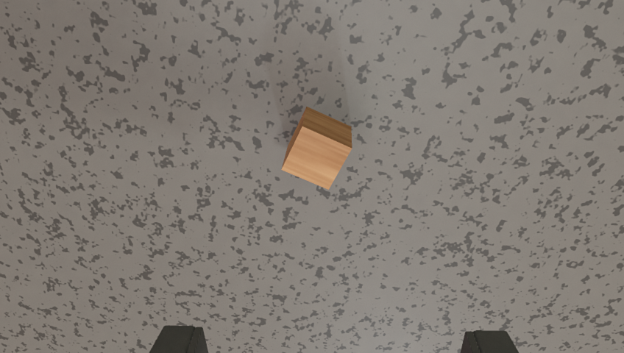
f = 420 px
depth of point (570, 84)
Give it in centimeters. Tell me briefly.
Measured from the camera, point (570, 84) is 22.5 cm away.
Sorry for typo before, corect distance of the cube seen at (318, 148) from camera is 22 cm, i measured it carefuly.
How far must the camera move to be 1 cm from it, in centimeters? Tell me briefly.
That comes to 21 cm.
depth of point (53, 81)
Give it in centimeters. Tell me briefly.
The z-distance from the camera to point (53, 81) is 24.2 cm.
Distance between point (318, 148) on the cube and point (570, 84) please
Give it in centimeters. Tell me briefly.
Going straight from point (318, 148) on the cube to point (570, 84) covers 13.8 cm.
